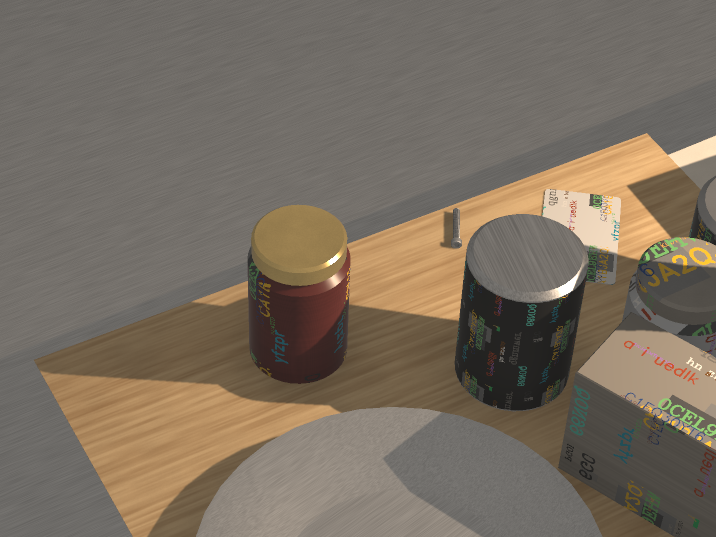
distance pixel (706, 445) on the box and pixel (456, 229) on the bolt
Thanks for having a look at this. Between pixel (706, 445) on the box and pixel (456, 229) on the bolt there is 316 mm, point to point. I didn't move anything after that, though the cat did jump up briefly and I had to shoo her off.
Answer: 316 mm
